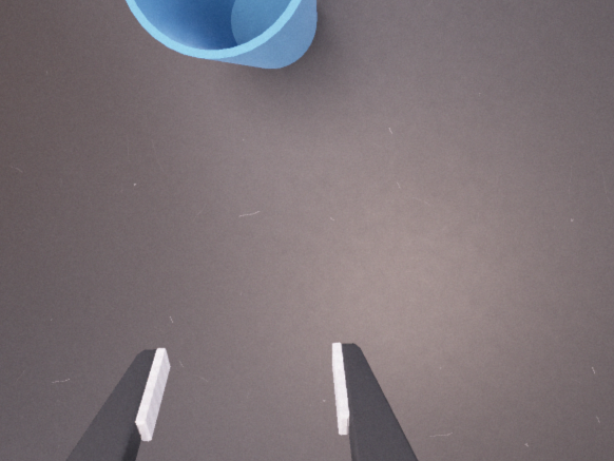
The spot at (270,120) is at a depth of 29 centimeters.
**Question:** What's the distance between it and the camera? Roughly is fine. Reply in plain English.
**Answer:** The spot at (270,120) sits 29 centimeters from the camera.

